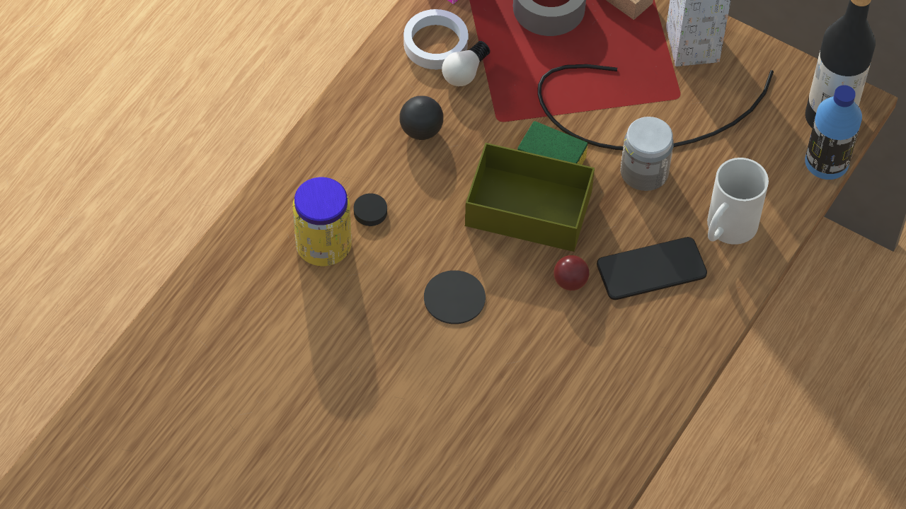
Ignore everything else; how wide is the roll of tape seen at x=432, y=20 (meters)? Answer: ~0.1 metres
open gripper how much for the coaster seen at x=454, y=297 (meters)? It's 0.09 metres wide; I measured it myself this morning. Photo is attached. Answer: 0.09 metres
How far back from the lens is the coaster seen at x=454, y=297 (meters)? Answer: ~3.34 metres
